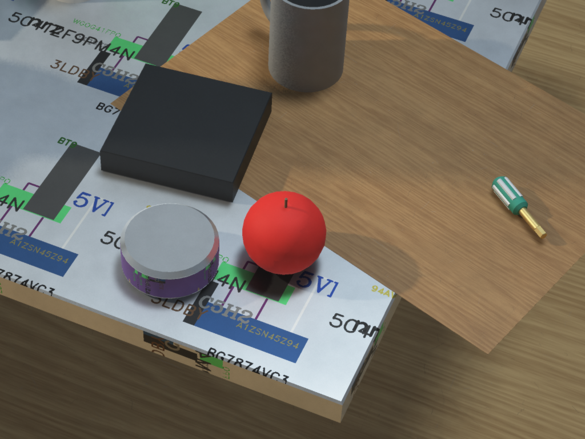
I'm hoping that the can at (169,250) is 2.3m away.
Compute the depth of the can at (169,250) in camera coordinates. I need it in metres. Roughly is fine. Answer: 1.3
